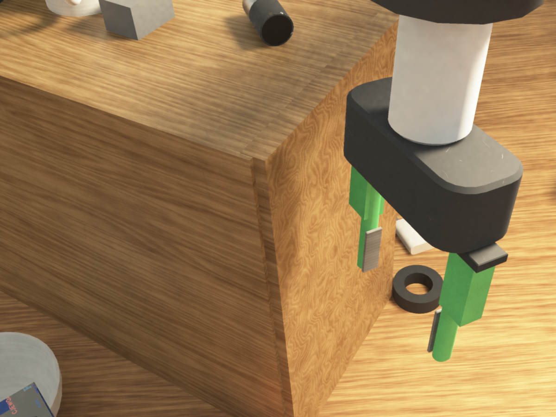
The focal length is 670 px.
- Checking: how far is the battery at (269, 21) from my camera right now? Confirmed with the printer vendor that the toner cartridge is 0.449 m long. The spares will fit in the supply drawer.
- 0.487 m
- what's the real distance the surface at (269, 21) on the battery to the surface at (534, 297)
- 0.465 m
